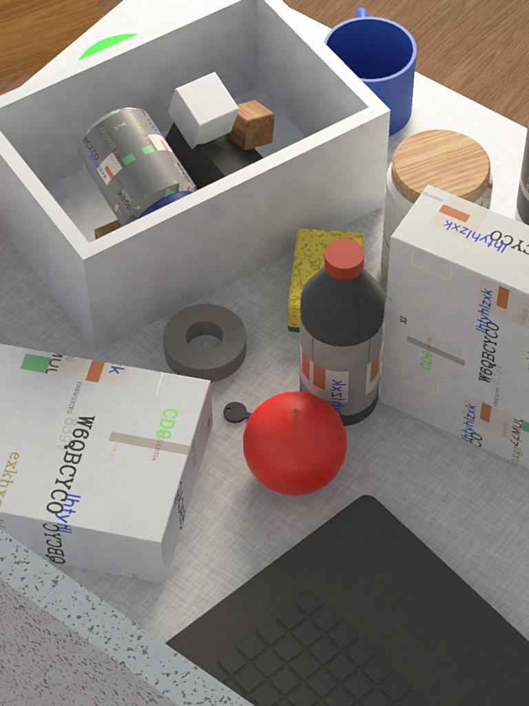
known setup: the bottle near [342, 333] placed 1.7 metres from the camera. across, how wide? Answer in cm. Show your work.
Depth = 170.0 cm, as given
Endpoints: (300, 331), (382, 332)
Size in pixels = sqrt((382 - 300)^2 + (332 - 331)^2) = 82 px
Focal length: about 1810 px
Physical size = depth * size in pixels / focal length = 170.0 * 82 / 1810 = 7.7 cm
